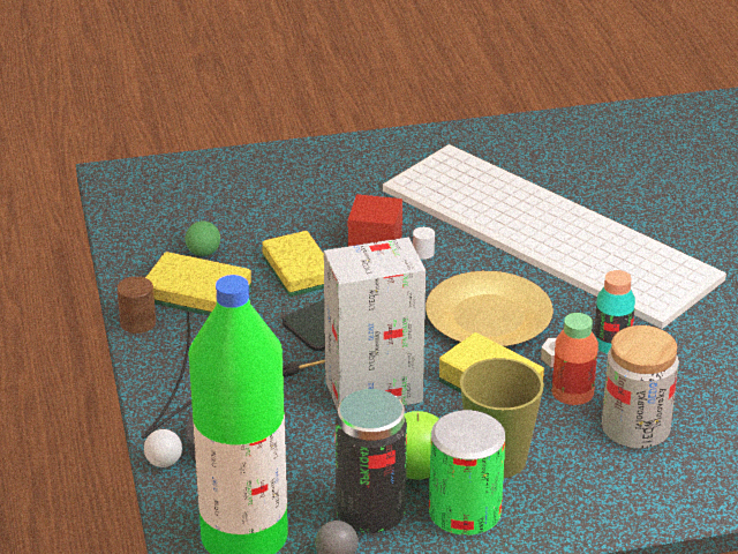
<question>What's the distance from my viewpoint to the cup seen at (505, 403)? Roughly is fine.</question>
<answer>Approx. 2.1 m.</answer>
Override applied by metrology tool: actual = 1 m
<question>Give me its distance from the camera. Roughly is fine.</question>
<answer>1 m.</answer>
